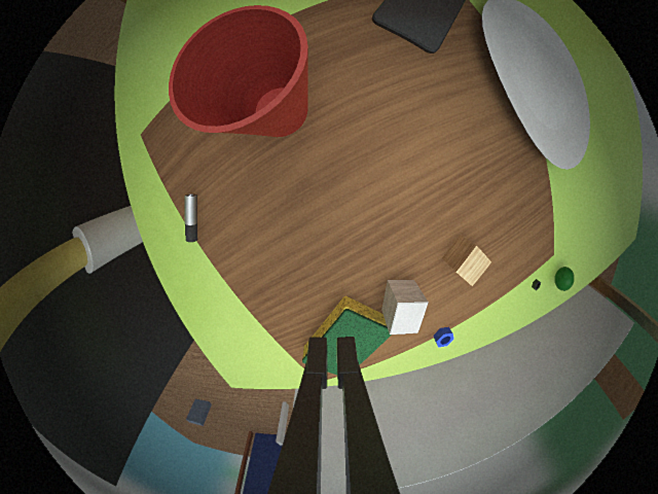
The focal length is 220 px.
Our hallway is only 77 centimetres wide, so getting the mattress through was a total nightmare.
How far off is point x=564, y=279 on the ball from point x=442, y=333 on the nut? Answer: I get 25.3 centimetres.
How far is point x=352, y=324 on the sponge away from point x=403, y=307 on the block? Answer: Just about 5.8 centimetres.
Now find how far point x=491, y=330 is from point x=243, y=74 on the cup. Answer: Straight line: 45.1 centimetres.
